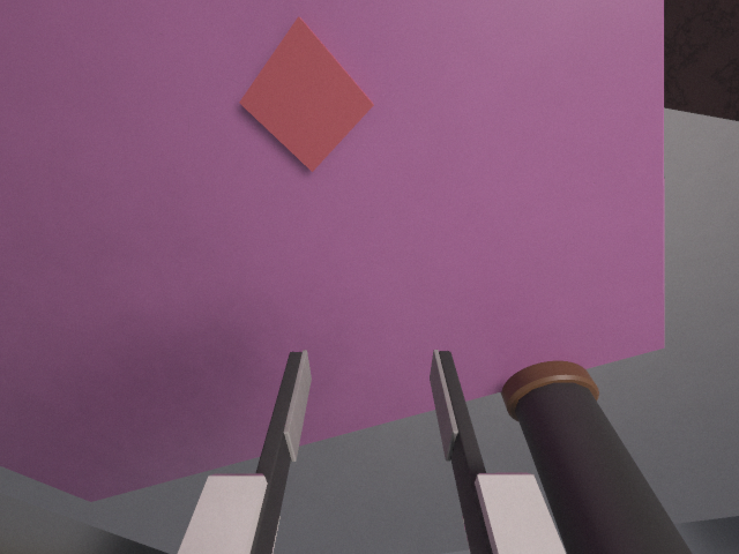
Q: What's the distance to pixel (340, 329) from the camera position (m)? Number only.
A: 0.295
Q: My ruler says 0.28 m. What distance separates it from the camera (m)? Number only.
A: 0.28
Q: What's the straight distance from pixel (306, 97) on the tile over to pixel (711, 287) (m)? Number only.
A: 1.85
